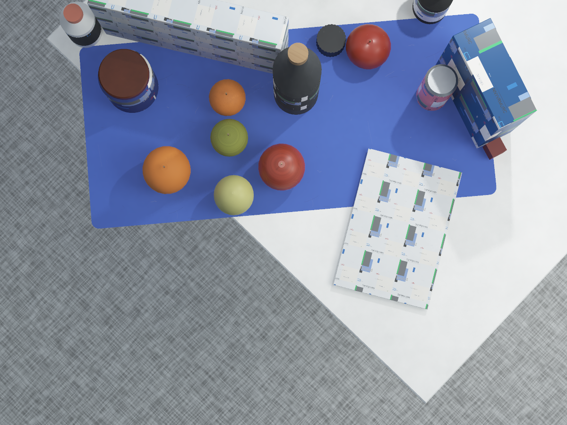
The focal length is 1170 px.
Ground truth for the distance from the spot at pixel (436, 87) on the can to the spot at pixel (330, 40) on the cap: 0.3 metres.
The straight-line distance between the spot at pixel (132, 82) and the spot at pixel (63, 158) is 1.1 metres.
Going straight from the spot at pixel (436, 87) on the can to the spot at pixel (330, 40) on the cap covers 0.3 metres.
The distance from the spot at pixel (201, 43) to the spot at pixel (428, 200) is 0.6 metres.
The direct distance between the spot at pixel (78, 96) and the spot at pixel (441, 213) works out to 1.4 metres.
